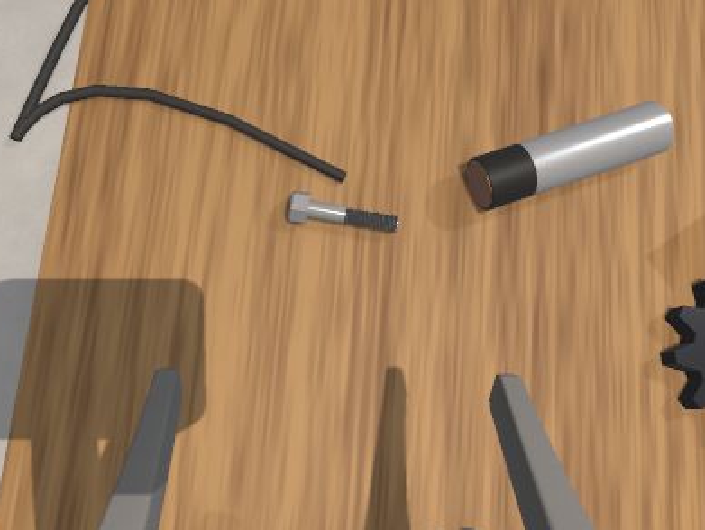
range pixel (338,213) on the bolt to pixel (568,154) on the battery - 0.076 m.
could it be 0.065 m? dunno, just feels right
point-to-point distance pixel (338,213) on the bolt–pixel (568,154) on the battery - 0.076 m.
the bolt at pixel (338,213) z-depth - 0.215 m.
